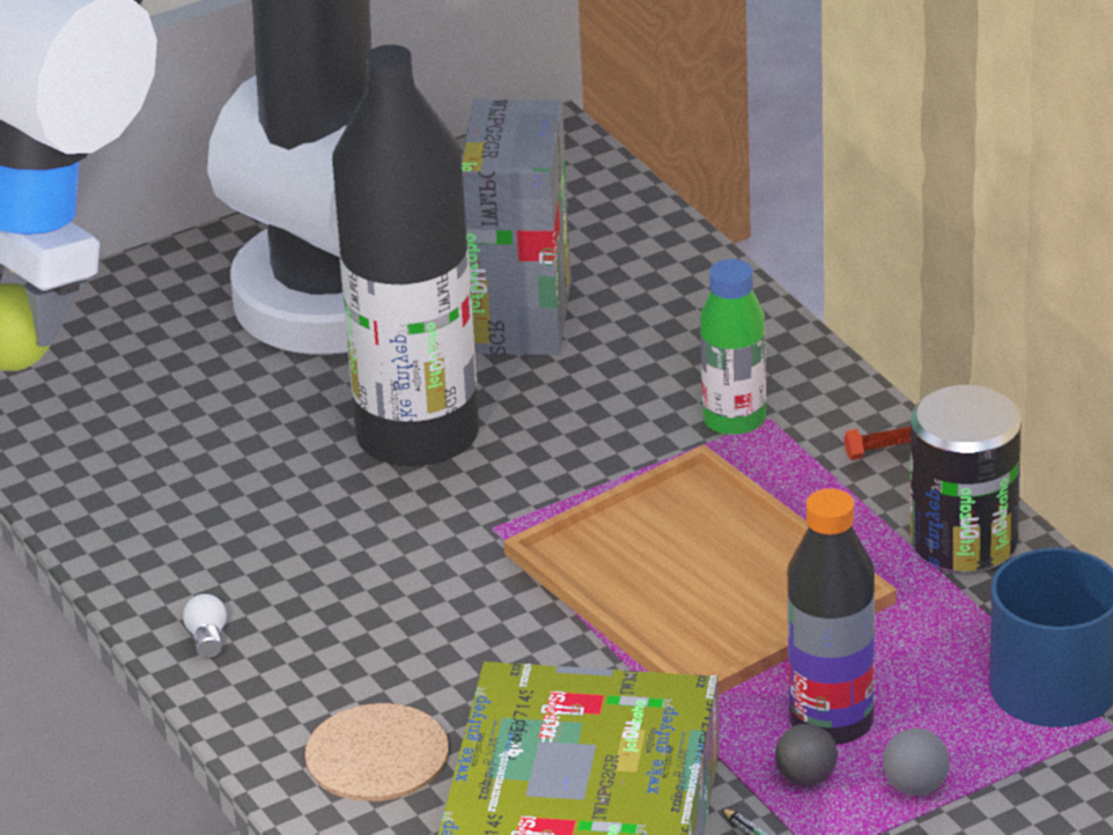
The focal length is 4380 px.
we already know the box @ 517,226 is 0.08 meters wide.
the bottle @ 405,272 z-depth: 3.18 meters
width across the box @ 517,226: 0.08 meters
